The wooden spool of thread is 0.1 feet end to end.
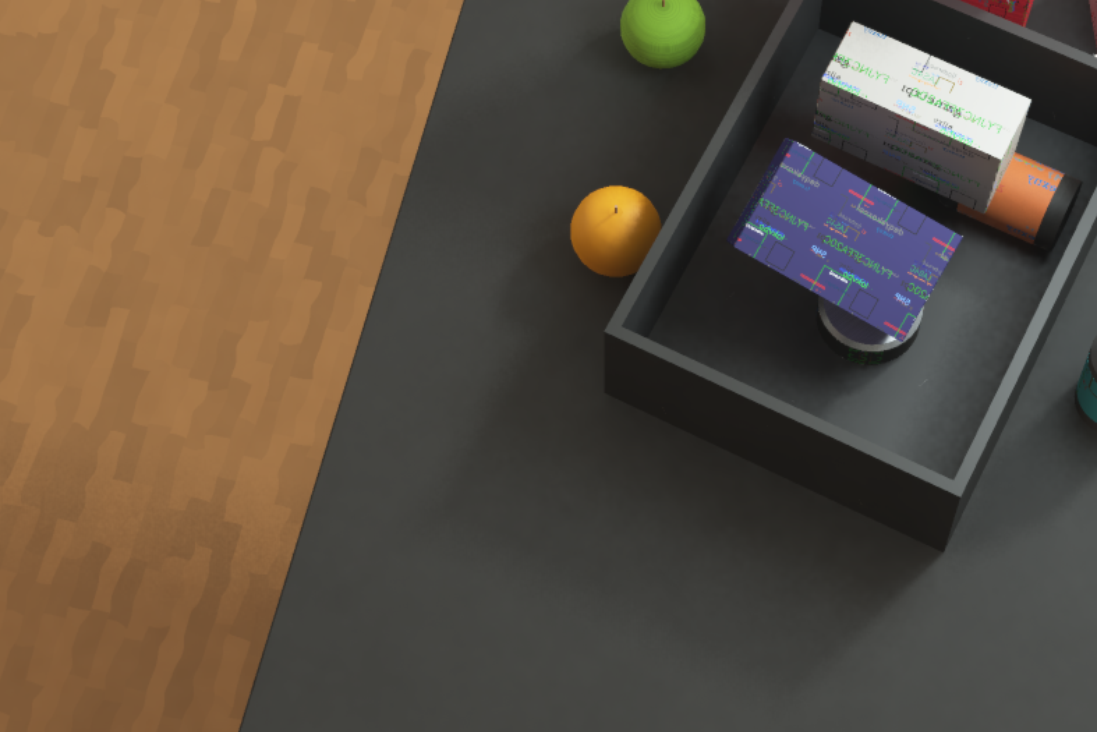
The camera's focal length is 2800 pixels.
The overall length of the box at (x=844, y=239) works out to 0.5 feet.
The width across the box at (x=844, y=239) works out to 0.3 feet.
